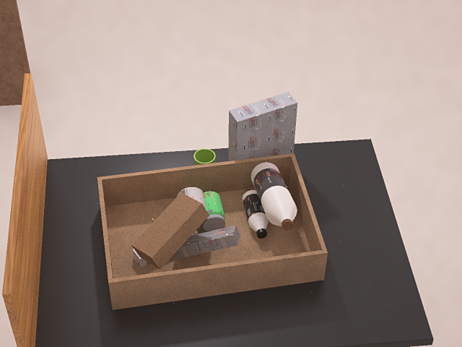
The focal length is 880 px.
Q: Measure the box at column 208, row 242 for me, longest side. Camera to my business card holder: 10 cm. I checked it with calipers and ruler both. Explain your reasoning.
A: Depth ≈ 248.7 cm
Edge pixels: (180, 248), (240, 234)
Size in the image = √((240 - 180)² + (248 - 234)²) = 62 px
Physical size = depth · size in the image / focal length = 248.7 · 62 / 880 = 17.5 cm
